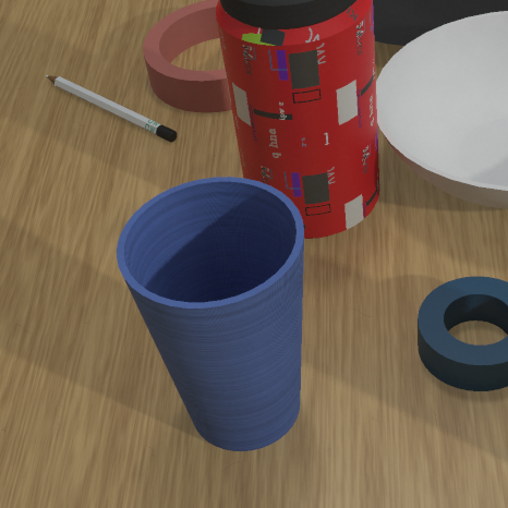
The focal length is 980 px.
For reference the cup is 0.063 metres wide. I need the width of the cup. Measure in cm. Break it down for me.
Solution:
Physical size ≈ 6.3 cm, as given
Answer: 6.3 cm
